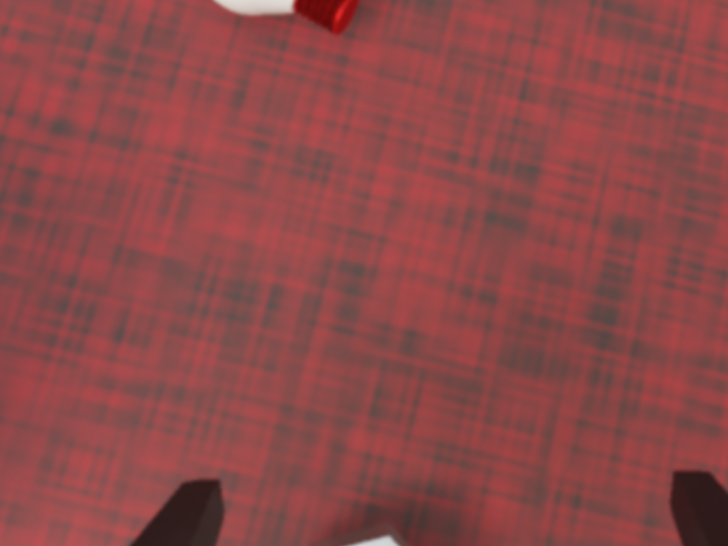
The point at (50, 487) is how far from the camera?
19.7 centimeters.
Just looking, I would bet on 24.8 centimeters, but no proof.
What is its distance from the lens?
19.7 centimeters.
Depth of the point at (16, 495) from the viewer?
19.7 centimeters.
